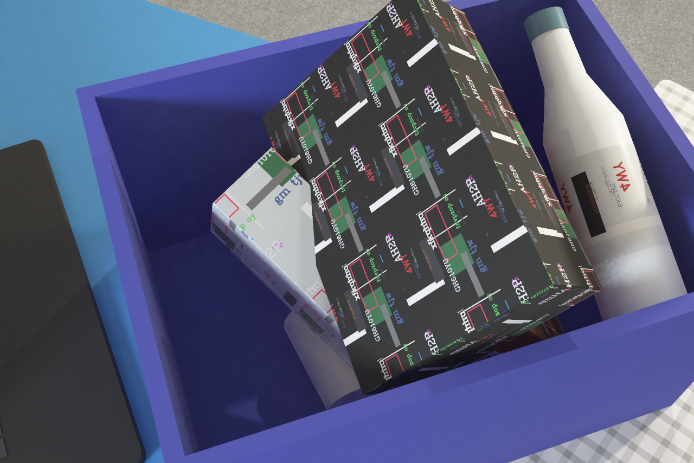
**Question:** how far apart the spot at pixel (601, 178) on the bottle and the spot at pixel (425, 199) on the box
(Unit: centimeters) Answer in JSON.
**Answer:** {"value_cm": 14.6}

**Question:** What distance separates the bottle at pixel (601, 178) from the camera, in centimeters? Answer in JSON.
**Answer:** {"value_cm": 60.3}

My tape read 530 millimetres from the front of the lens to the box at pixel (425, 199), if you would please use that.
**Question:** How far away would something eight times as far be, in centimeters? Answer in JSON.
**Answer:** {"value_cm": 424}

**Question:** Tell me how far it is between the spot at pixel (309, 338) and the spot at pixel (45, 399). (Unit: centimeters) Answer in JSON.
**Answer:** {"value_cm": 22.6}

